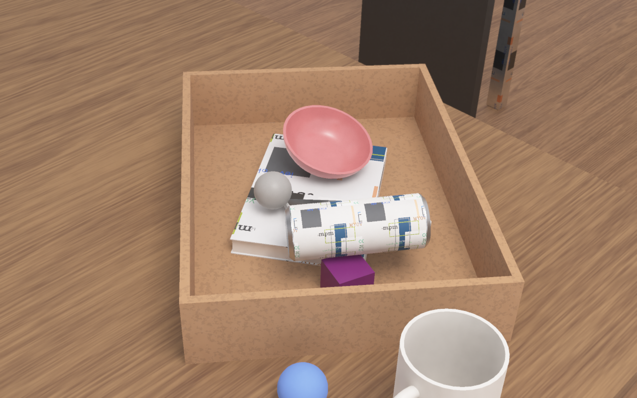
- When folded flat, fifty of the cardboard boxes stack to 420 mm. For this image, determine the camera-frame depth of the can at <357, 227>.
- About 777 mm.
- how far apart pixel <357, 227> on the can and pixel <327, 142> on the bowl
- About 219 mm.
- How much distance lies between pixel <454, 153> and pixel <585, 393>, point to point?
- About 292 mm.
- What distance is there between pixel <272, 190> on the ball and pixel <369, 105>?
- About 263 mm.
